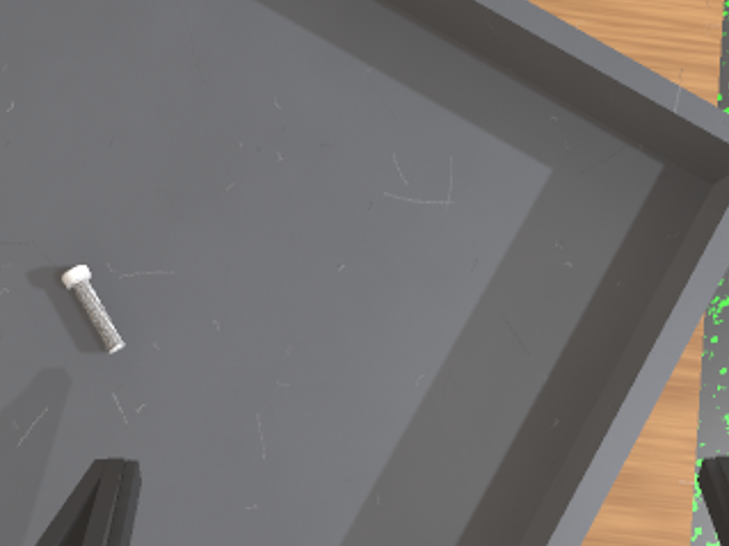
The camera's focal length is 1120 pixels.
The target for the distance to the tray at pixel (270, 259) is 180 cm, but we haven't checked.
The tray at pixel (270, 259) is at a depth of 32.3 cm.
